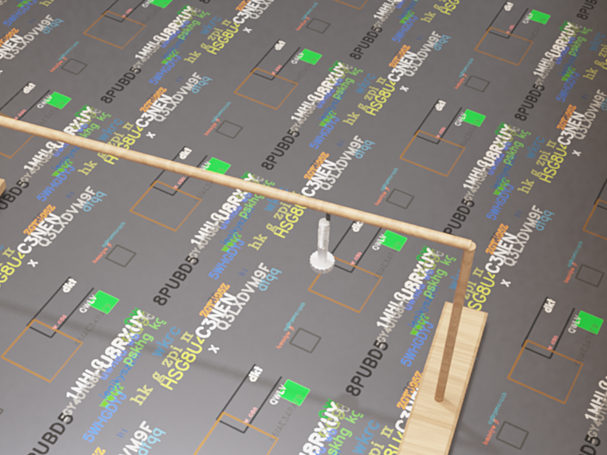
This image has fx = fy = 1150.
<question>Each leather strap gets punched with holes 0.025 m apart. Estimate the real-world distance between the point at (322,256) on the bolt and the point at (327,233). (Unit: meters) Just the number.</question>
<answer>0.02</answer>
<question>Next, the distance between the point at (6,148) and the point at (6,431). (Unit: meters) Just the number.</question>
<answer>0.257</answer>
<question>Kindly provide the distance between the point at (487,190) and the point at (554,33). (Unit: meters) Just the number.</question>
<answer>0.208</answer>
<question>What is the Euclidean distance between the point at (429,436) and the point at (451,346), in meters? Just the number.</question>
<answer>0.067</answer>
